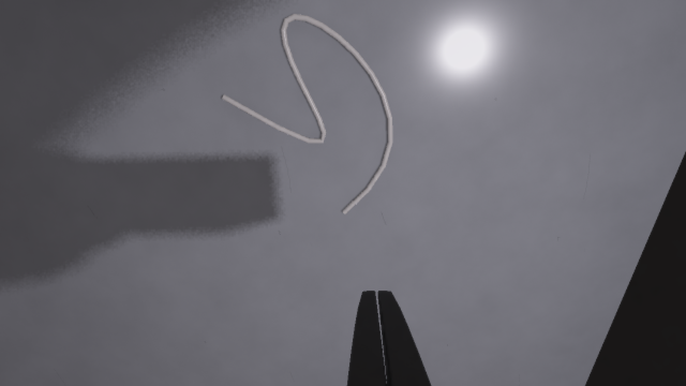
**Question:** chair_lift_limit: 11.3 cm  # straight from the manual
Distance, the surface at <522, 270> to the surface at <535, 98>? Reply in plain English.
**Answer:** The straight-line distance between the surface at <522, 270> and the surface at <535, 98> is 18.2 cm.

